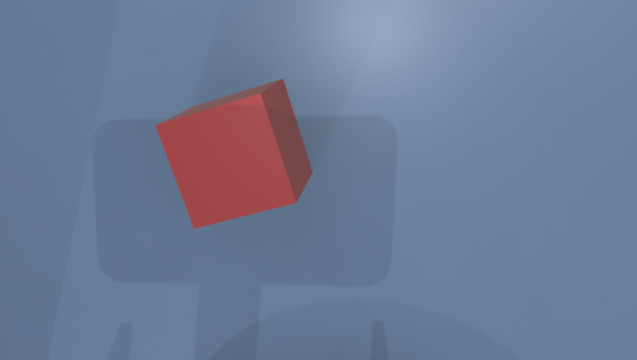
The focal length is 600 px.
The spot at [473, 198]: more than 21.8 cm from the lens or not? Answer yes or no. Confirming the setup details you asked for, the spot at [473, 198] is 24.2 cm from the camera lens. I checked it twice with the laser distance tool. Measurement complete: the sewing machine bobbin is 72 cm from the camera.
Yes
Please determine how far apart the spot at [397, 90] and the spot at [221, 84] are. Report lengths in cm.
~7 cm
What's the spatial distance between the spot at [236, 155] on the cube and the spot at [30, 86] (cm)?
~11 cm
